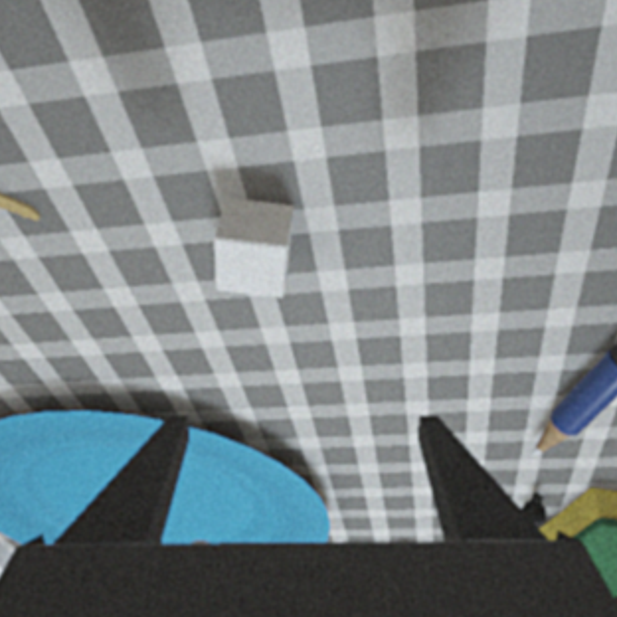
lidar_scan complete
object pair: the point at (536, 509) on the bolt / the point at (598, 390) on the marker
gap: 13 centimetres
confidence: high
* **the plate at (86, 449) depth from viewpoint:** 34 centimetres
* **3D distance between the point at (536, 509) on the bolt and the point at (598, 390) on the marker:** 13 centimetres
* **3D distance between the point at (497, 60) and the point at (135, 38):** 11 centimetres
